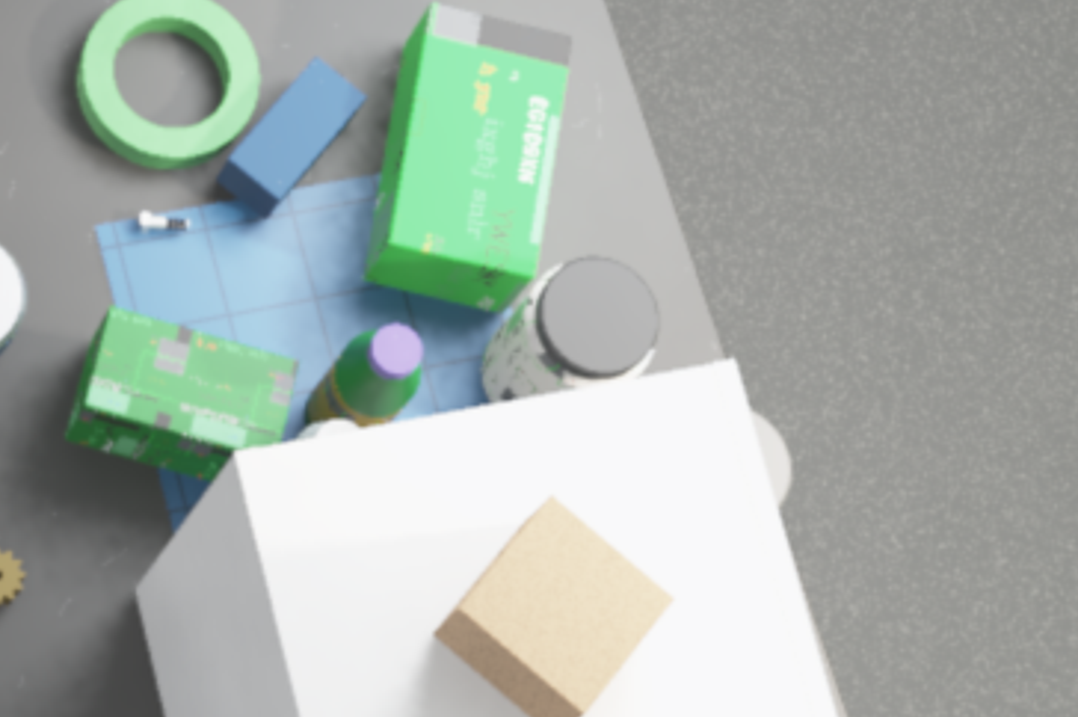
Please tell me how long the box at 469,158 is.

0.6 feet

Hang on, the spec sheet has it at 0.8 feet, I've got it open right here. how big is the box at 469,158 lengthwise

0.8 feet

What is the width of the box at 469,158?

0.5 feet

